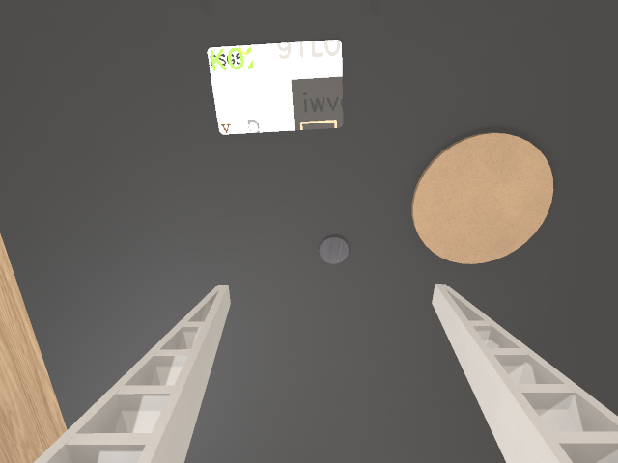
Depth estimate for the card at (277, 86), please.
The depth is 23.5 cm.
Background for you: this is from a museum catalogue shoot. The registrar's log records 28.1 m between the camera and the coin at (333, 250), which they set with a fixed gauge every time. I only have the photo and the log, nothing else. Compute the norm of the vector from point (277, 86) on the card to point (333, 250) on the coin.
Estimated: 12.7 cm.
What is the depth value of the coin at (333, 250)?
I think there's been a mix-up: it looks like 28.1 cm, not 28.1 m.
